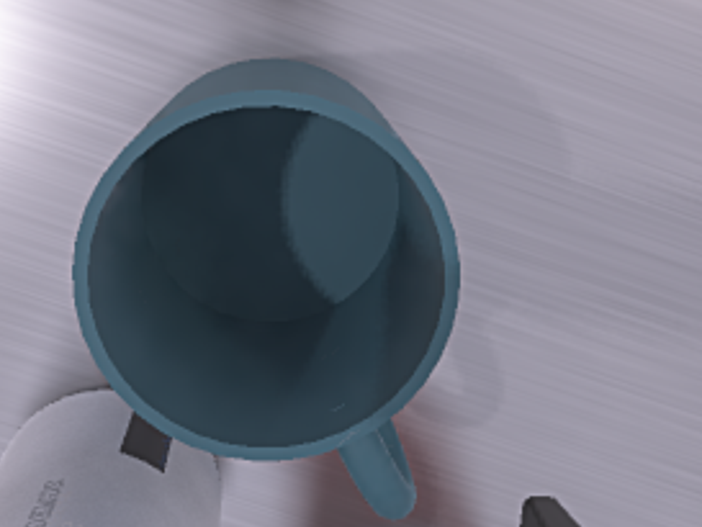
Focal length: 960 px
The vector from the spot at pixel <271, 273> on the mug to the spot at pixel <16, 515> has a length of 9.3 centimetres.
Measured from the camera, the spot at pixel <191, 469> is 25.9 centimetres away.
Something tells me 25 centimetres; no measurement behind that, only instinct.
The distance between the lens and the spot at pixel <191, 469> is 25.9 centimetres.
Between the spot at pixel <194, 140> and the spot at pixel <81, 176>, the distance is 3.4 centimetres.
